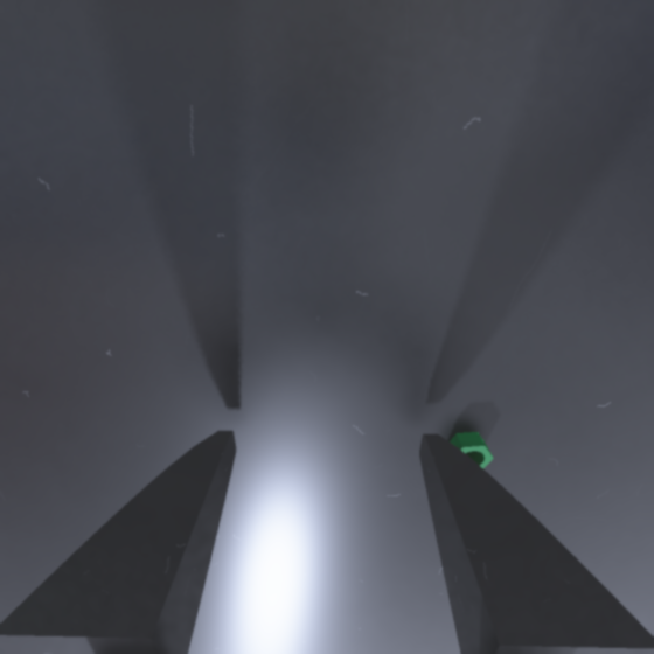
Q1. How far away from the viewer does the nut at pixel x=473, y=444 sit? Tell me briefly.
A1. The nut at pixel x=473, y=444 sits 0.125 m from the camera.

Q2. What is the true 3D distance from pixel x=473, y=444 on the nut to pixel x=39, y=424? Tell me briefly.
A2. As the crow flies, pixel x=473, y=444 on the nut to pixel x=39, y=424 is 0.151 m.

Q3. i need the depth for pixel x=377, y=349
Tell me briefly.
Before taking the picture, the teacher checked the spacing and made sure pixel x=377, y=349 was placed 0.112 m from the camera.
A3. The distance from the camera to pixel x=377, y=349 is 0.112 m.

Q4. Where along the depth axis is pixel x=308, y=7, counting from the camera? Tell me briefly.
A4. Pixel x=308, y=7 has a depth from the camera of 0.072 m.

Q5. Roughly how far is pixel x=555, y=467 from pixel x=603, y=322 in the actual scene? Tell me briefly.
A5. The 3D distance between pixel x=555, y=467 and pixel x=603, y=322 comes to 0.063 m.

